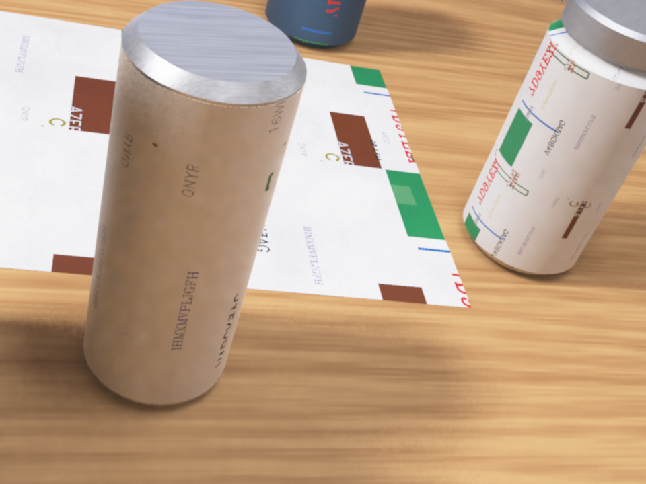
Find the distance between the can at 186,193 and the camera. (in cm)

I'd estimate 24.3 cm.

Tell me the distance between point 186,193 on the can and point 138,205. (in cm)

1.7 cm

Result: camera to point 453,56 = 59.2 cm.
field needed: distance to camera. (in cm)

Depth: 59.2 cm.

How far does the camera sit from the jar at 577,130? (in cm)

That's 36.8 cm.

